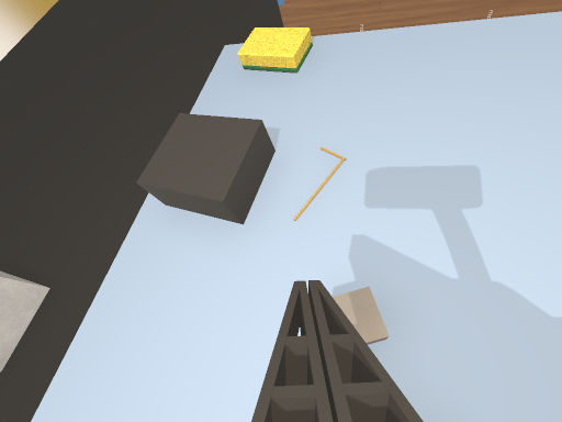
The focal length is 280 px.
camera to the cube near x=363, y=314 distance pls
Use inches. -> 7.3 inches
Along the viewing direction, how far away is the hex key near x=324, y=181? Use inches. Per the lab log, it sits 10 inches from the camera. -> 10 inches
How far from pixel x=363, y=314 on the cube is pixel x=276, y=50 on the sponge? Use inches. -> 12 inches
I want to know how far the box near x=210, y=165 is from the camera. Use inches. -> 9.5 inches
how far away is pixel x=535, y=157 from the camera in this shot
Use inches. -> 8.5 inches
